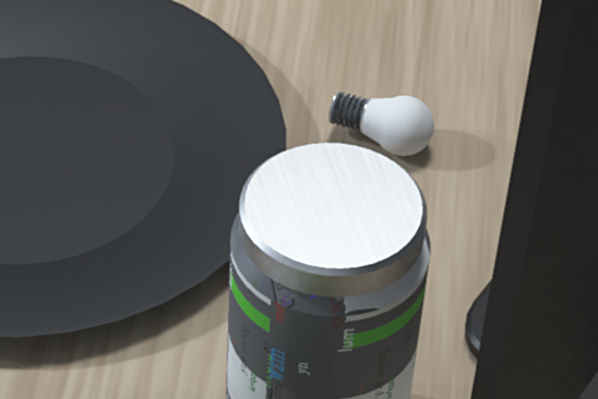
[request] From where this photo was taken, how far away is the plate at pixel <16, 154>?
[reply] 0.88 meters, roughly.
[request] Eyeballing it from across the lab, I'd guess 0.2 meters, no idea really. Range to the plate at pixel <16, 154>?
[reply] About 0.88 meters from the camera.
